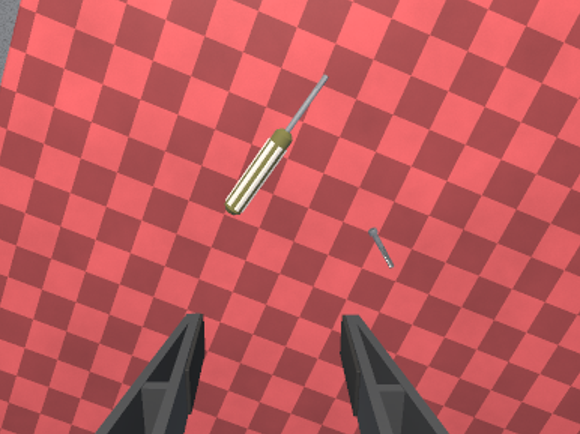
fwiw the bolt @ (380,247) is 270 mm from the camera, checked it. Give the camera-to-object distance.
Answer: 270 mm
